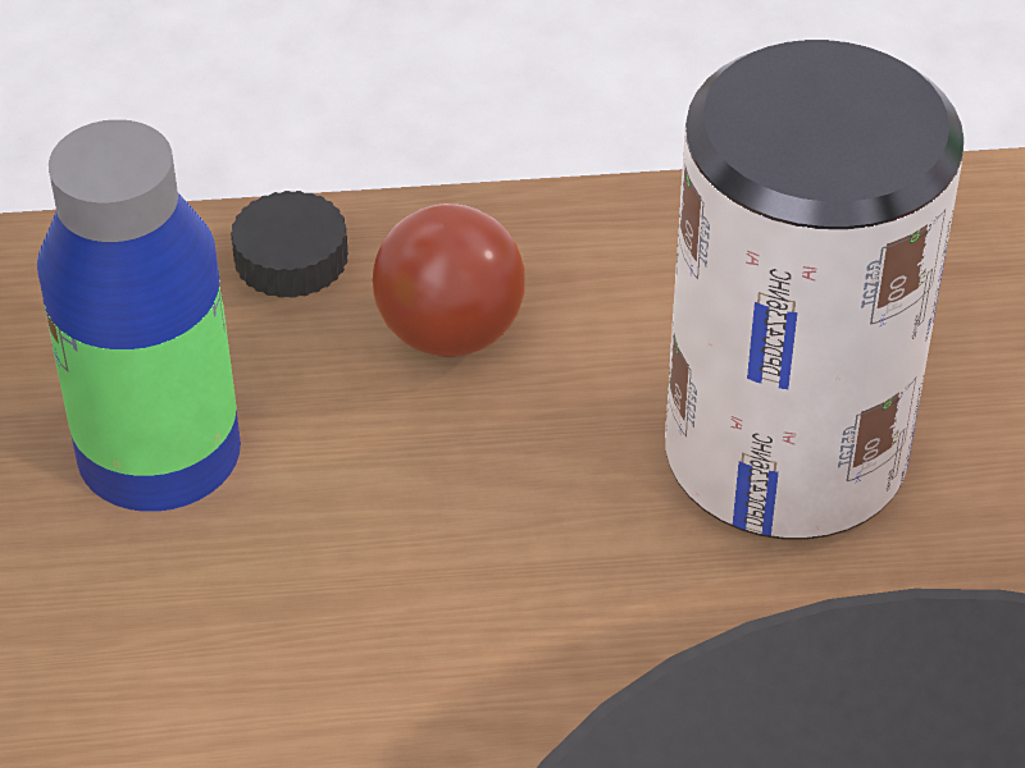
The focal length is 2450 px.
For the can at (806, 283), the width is 6.4 cm.
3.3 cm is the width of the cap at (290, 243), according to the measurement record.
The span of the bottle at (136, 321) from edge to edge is 4.4 cm.
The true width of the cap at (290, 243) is 3.3 cm.
